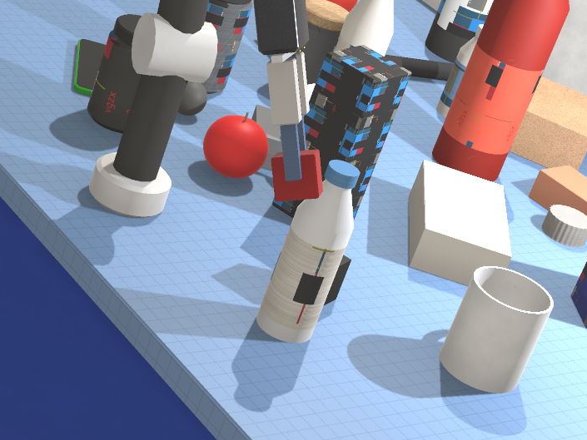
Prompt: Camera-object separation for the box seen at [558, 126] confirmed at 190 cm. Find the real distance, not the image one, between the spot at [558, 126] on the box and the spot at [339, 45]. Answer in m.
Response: 0.29m

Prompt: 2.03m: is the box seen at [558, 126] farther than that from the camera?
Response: no

